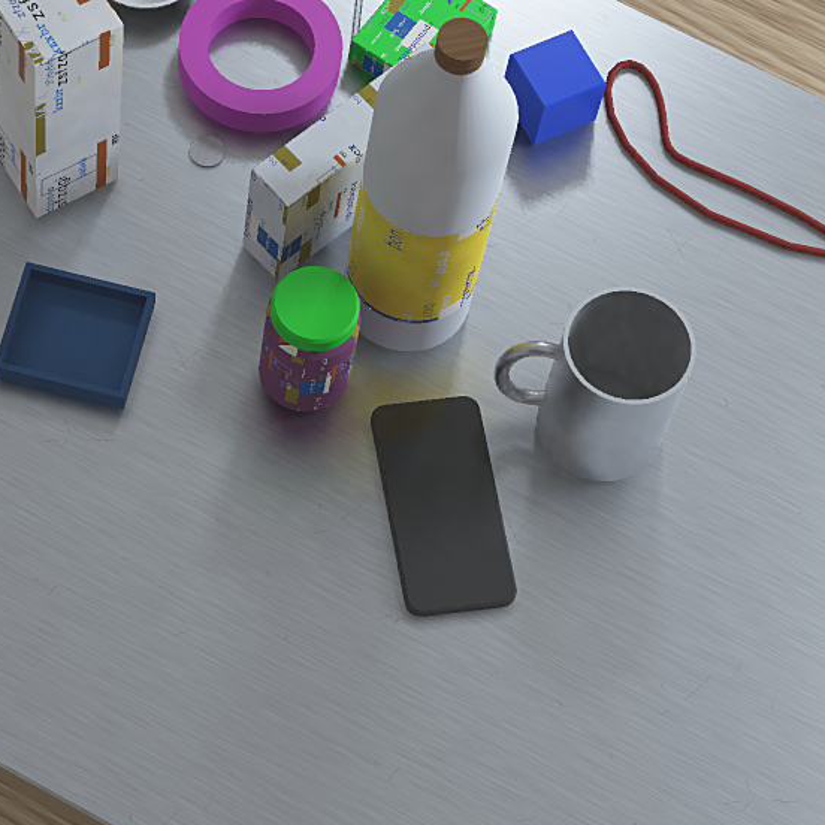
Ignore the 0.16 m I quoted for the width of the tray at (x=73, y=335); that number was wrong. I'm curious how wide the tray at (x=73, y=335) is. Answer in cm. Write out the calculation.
Depth ≈ 201.3 cm
Endpoints: (8, 318), (140, 351)
Size in pixels = √((140 - 8)² + (351 - 318)²) = 136 px
Focal length ≈ 2980 px
Real size = depth × size in pixels / focal length = 201.3 × 136 / 2980 = 9.2 cm
